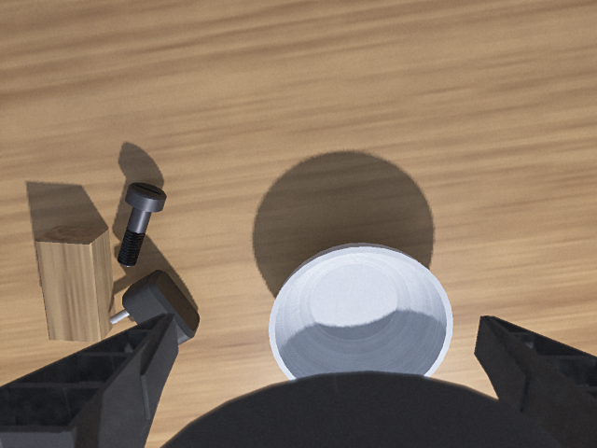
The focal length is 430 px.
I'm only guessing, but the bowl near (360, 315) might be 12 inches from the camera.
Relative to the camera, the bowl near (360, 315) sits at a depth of 9.7 inches.
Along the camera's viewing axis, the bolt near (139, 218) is 8.5 inches out.
